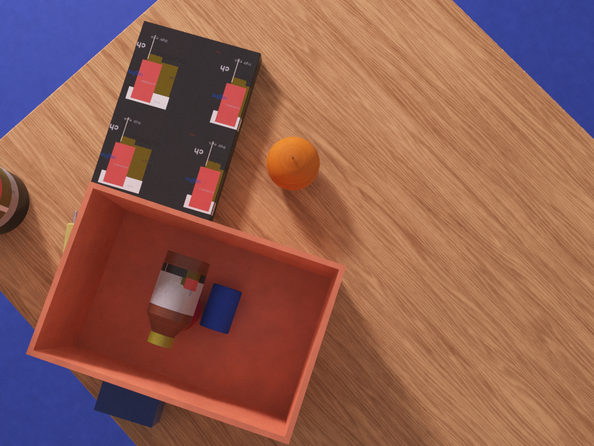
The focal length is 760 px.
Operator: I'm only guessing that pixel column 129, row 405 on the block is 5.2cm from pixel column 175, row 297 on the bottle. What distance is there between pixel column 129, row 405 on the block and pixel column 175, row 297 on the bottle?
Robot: That's roughly 15.9cm.
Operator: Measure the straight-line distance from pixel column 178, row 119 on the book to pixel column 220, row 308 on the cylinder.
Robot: My estimate is 25.4cm.
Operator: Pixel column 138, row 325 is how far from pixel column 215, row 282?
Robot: Approximately 11.4cm.
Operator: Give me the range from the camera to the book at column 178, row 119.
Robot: Maybe 100.1cm.
